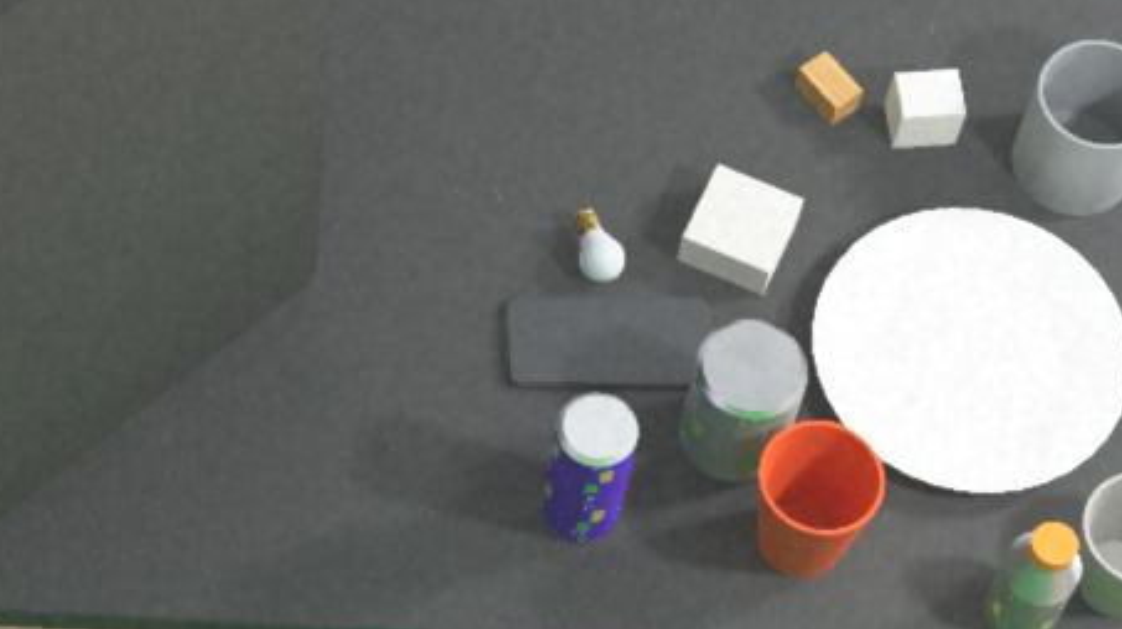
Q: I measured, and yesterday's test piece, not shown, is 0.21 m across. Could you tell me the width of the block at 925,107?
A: 0.05 m
